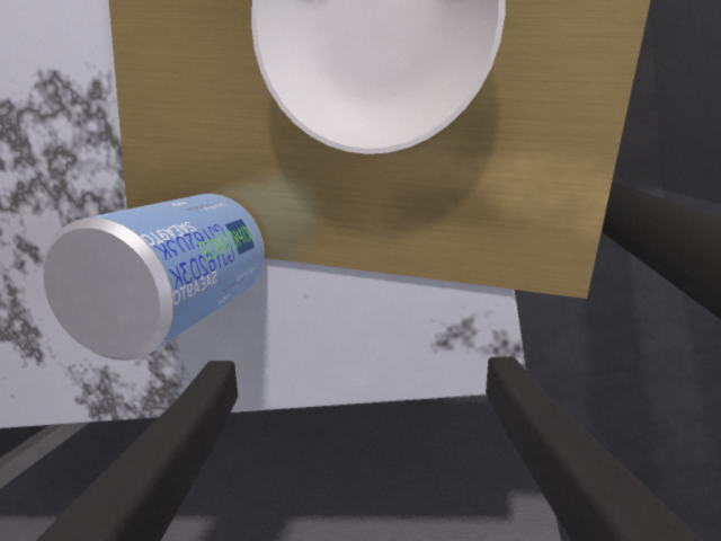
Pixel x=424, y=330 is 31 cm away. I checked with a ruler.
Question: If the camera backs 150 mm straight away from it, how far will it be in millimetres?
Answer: 460 mm

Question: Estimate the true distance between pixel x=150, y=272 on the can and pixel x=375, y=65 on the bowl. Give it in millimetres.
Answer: 168 mm

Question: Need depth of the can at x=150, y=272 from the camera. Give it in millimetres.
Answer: 213 mm

